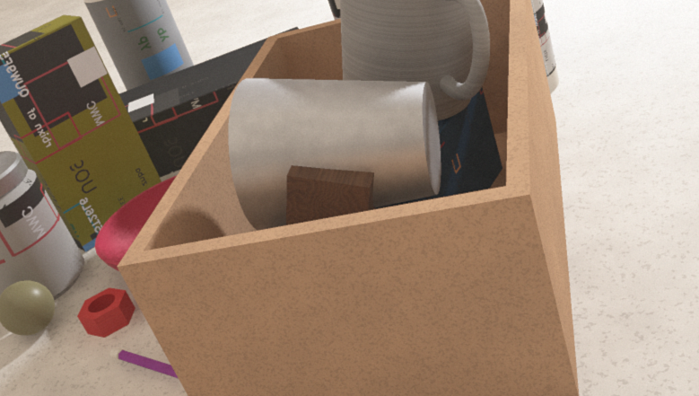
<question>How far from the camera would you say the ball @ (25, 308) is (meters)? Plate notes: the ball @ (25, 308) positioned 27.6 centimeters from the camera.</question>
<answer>0.276 metres</answer>
